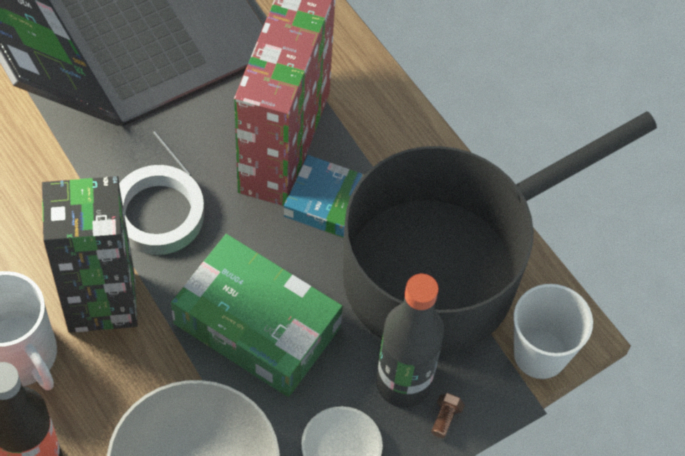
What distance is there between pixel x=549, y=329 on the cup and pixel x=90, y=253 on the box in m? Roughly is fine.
0.5
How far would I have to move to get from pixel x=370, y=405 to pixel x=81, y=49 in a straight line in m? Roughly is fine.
0.6
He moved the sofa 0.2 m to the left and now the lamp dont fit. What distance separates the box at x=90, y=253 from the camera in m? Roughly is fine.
1.6
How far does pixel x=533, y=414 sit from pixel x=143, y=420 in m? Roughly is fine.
0.4
